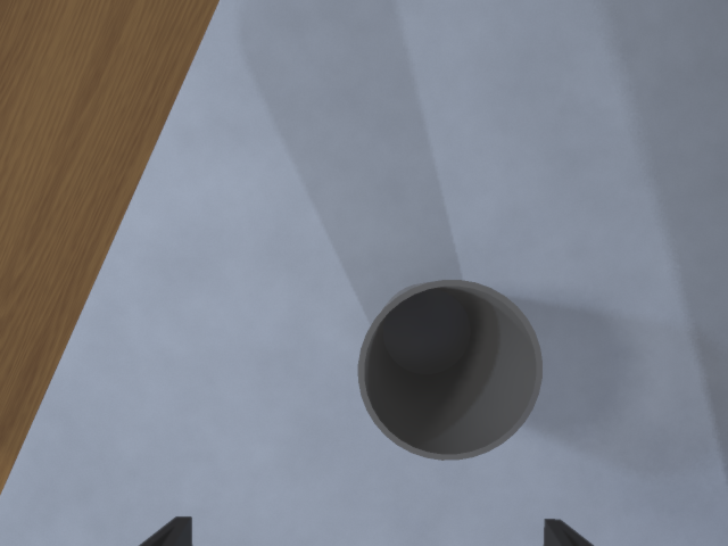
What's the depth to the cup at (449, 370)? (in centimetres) 34.8 centimeters
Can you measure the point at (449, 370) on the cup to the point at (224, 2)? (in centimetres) 26 centimeters
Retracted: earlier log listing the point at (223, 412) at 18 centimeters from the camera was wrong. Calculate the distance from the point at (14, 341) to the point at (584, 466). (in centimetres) 116.3 centimeters
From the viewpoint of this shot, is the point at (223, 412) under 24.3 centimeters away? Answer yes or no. No
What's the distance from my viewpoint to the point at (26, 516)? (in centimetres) 36.2 centimeters
